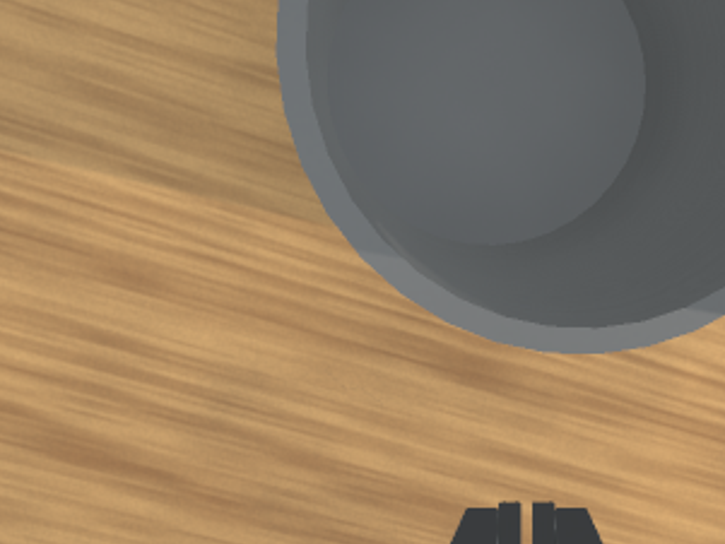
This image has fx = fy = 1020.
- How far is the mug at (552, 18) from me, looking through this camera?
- That's 19.1 centimeters.
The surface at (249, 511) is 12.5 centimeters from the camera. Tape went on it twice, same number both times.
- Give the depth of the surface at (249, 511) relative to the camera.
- It's 12.5 centimeters away.
